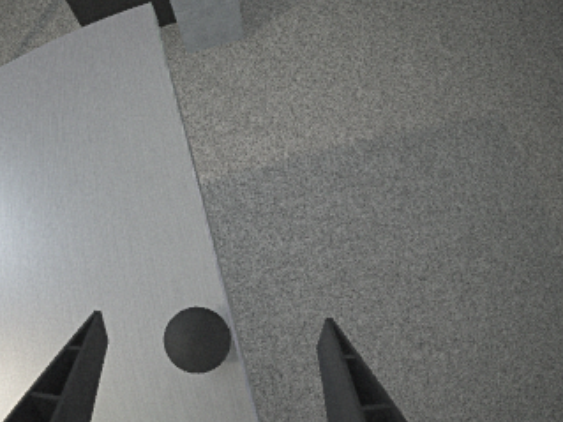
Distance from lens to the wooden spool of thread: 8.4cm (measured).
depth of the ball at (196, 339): 18.2cm
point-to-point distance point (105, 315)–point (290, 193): 105.6cm
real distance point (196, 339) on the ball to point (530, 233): 148.3cm
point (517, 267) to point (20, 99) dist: 149.7cm
